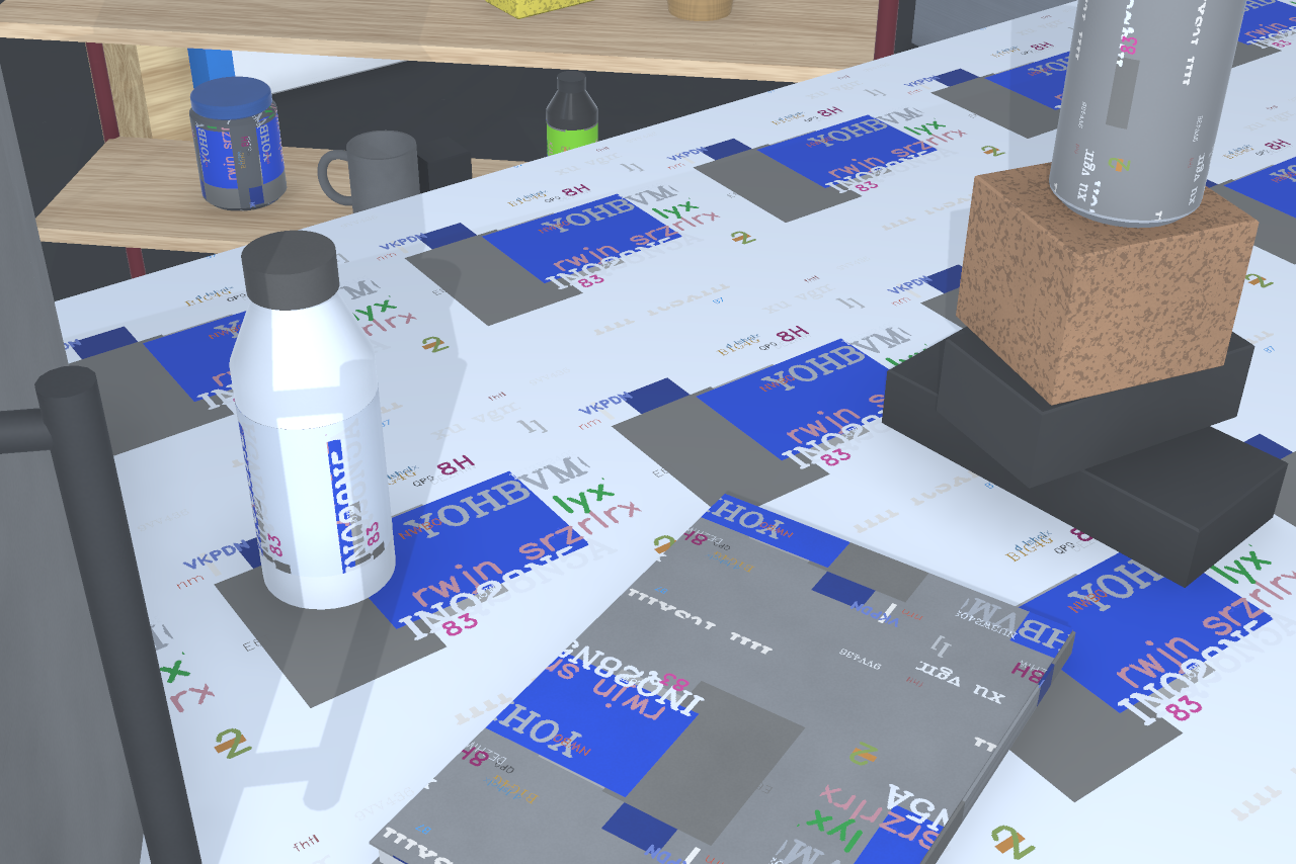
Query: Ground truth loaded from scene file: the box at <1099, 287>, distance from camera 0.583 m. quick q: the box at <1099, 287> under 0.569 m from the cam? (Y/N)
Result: N
